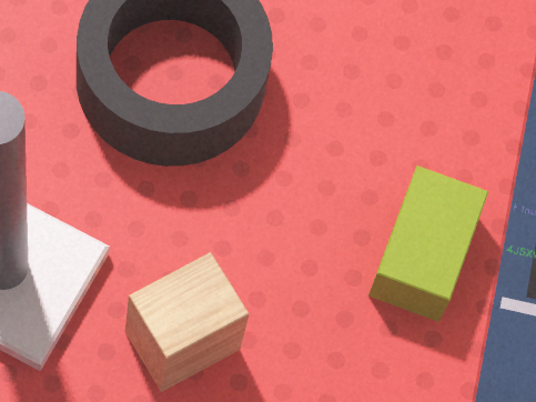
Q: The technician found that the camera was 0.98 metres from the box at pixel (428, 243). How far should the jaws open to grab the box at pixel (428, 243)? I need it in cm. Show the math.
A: Distance ≈ 98.0 cm, as given
Opposite edges: (392, 230), (464, 256)
Size in pixels = sqrt((464 - 392)^2 + (256 - 230)^2) = 77 px
Focal length ≈ 2270 px
Real size = distance * size in pixels / focal length = 98.0 * 77 / 2270 = 3.3 cm
